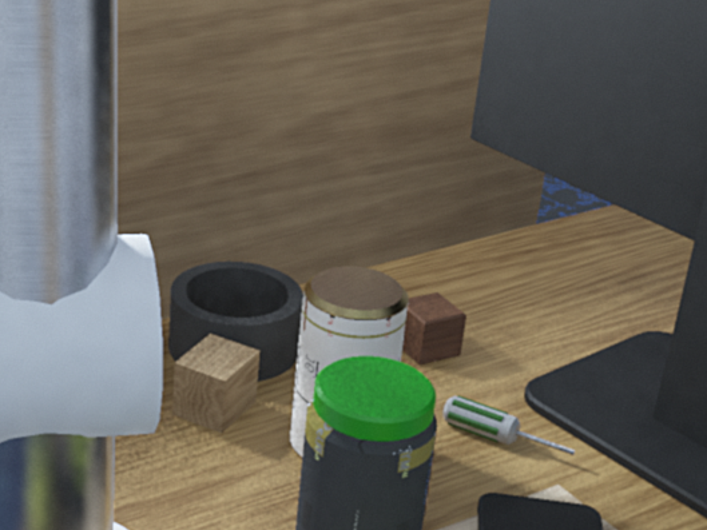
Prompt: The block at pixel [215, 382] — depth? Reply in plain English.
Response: Looks like 915 mm.

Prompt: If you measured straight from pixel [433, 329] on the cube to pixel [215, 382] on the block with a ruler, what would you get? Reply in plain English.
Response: Just about 188 mm.

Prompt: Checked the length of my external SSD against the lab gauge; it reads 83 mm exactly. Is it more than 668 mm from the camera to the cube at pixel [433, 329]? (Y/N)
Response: Y

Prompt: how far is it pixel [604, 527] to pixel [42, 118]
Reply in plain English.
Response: That's roughly 470 mm.

